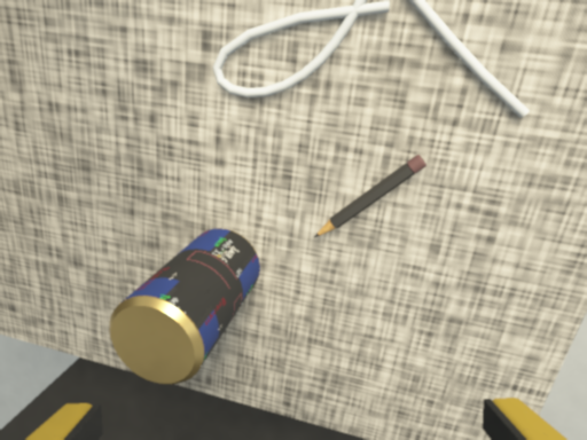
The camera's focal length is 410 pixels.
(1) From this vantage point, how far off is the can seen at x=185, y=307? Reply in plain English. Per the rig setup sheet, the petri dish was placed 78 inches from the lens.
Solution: Approximately 10 inches.
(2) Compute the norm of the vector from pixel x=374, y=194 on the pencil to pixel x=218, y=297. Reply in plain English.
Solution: About 5 inches, straight-line.
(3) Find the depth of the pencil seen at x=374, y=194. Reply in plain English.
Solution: Approximately 12 inches.
